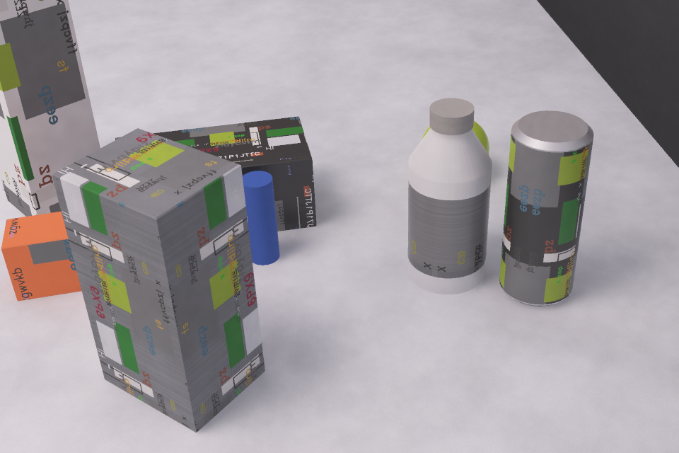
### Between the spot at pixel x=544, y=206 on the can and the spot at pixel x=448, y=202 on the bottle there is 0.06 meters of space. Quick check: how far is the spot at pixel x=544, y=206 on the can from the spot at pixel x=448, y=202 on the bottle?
0.06 meters.

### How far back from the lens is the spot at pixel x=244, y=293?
0.503 meters.

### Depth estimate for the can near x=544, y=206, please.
0.541 meters.

